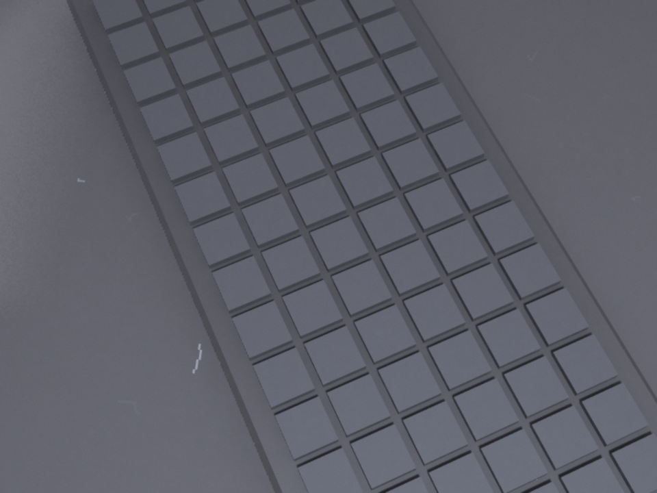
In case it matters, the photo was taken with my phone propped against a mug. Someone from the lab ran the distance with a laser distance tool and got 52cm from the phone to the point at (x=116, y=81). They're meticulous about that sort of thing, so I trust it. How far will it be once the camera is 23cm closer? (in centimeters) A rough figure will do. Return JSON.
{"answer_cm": 29}

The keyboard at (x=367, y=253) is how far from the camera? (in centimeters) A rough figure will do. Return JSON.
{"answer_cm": 47}

